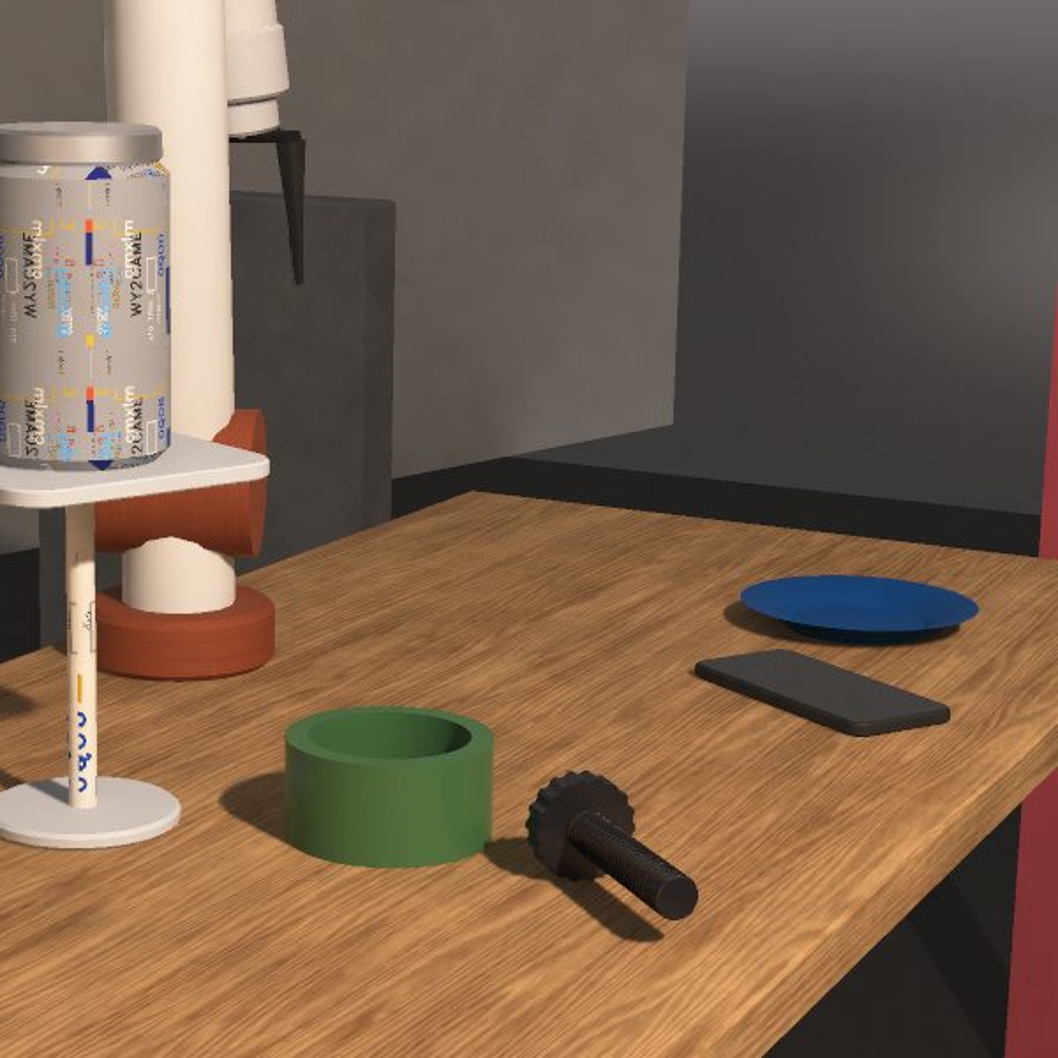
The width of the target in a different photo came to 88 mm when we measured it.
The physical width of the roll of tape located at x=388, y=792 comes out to 95 mm.
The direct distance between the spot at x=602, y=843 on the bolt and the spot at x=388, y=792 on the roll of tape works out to 104 mm.
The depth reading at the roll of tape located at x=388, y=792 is 1176 mm.
